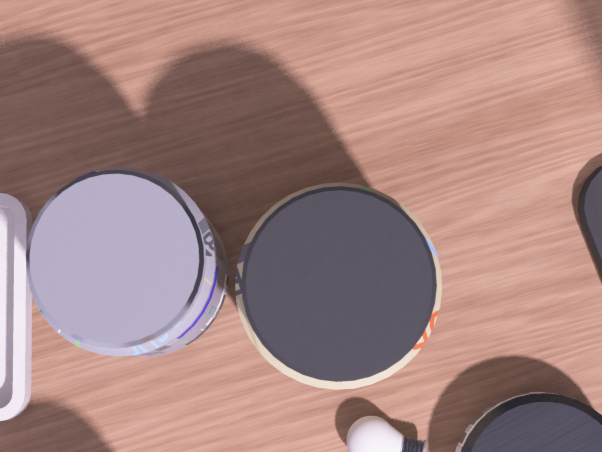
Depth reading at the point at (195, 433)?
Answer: 780 mm
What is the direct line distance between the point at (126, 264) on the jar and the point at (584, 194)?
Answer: 249 mm
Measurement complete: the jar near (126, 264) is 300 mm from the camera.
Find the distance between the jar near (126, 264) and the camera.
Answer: 300 mm
